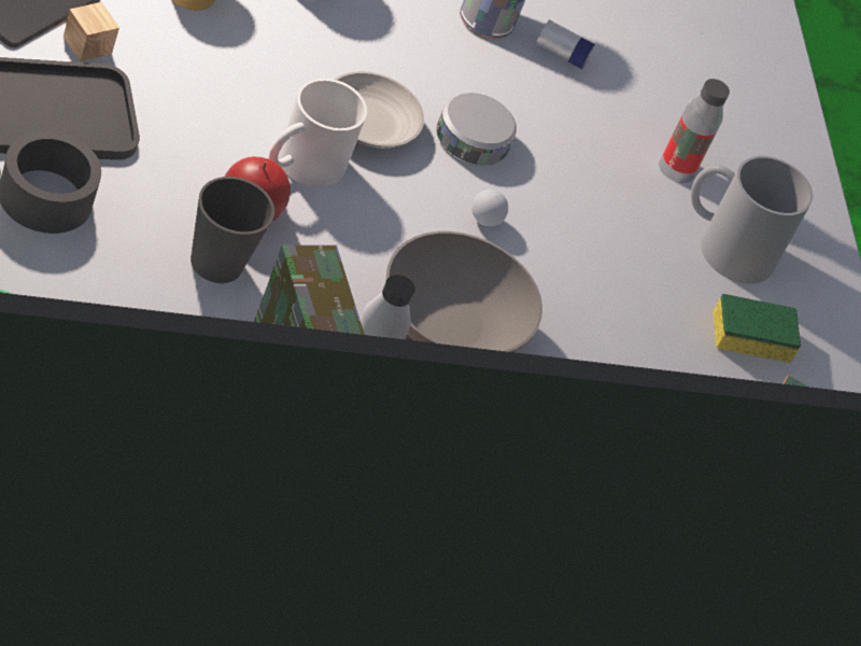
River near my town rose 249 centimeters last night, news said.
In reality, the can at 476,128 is 8 centimeters wide.
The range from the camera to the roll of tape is 297 centimeters.
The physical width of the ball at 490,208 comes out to 4 centimeters.
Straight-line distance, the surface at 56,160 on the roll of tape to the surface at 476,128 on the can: 48 centimeters.
